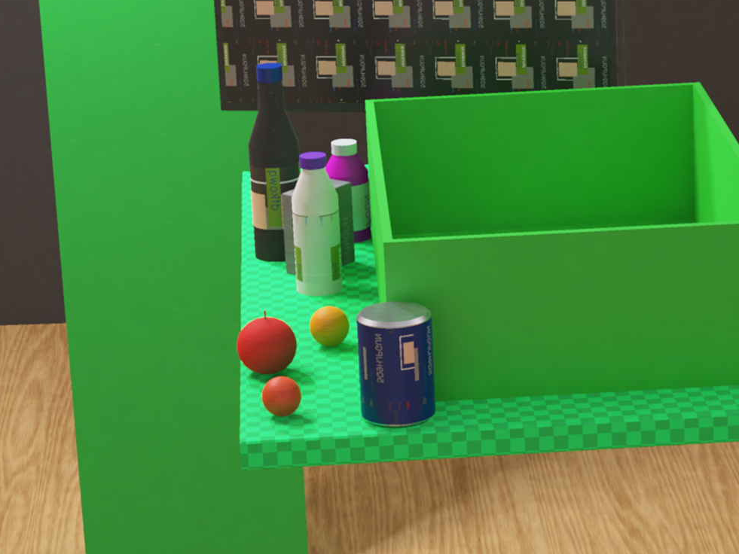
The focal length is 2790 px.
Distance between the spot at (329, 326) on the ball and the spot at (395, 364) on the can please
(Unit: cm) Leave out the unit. 26
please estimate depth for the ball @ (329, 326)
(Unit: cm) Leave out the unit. 297
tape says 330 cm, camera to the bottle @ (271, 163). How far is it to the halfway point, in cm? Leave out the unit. 165
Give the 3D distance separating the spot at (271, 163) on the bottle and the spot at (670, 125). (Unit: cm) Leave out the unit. 49
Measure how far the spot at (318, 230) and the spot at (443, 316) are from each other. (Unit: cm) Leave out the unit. 40
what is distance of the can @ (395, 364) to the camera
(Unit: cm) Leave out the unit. 275
